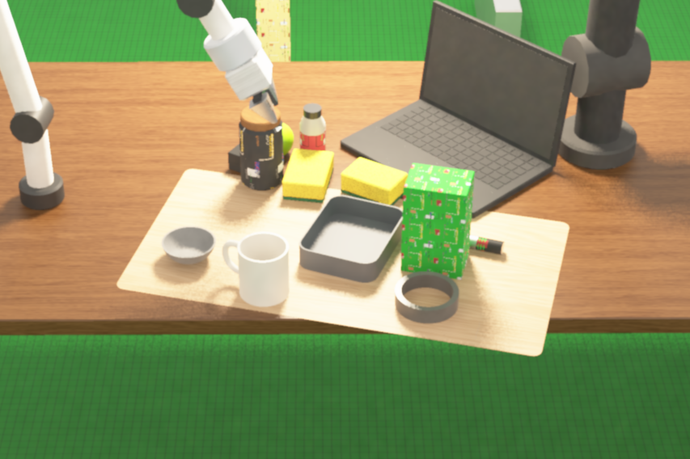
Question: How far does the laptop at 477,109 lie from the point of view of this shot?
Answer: 2.55 m

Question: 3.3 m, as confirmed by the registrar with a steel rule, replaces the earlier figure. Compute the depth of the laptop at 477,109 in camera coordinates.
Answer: 3.3 m

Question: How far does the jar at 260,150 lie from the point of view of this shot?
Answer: 3.07 m

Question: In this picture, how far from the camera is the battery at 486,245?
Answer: 2.95 m

